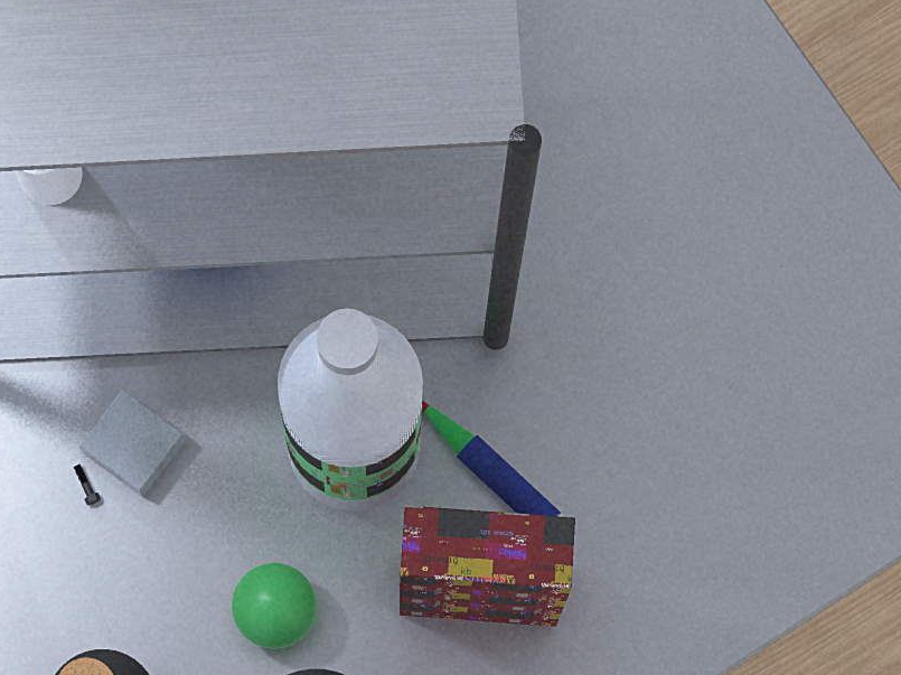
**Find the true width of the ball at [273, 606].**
approximately 5cm

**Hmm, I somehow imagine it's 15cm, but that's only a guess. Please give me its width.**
approximately 5cm

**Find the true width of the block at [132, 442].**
approximately 5cm

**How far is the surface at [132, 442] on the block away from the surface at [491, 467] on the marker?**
approximately 21cm

